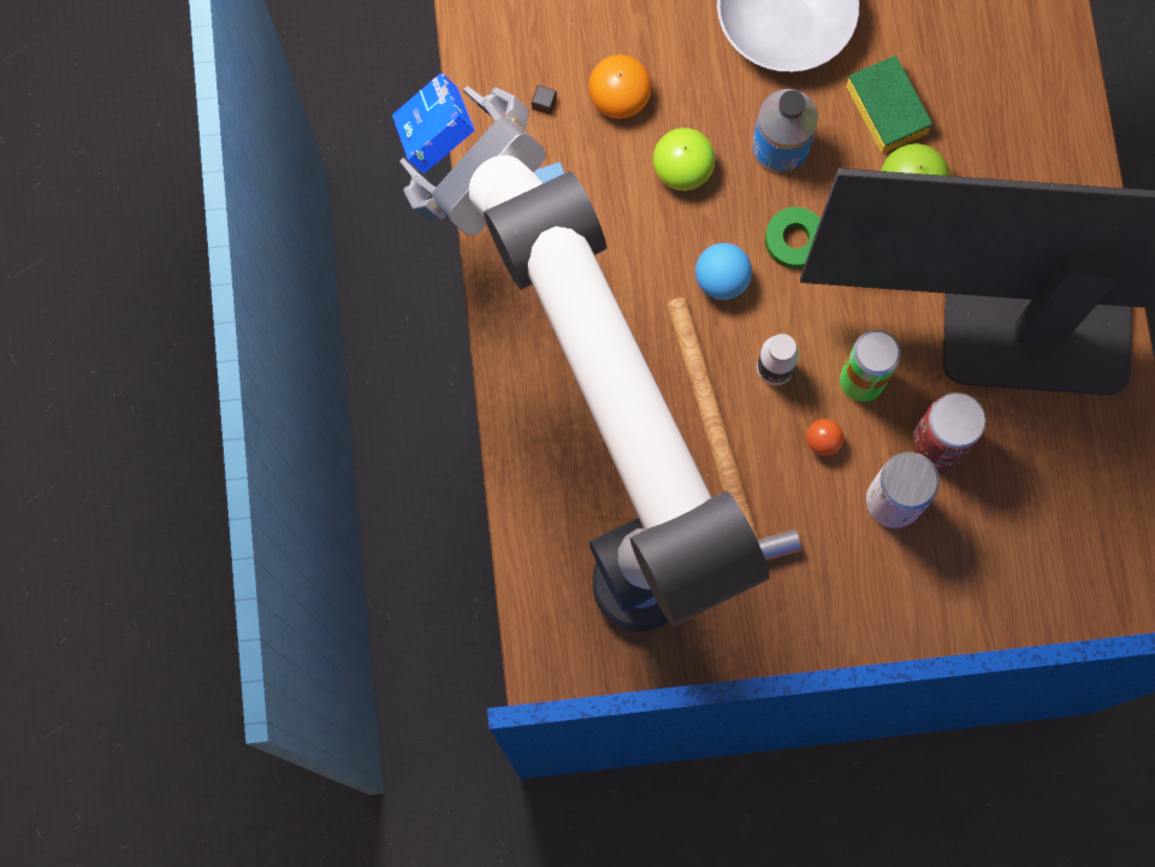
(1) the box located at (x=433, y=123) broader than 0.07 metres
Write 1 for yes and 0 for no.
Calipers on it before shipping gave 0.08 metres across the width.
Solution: 1
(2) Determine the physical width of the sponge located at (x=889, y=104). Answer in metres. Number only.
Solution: 0.07
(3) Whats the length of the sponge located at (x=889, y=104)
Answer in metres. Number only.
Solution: 0.11
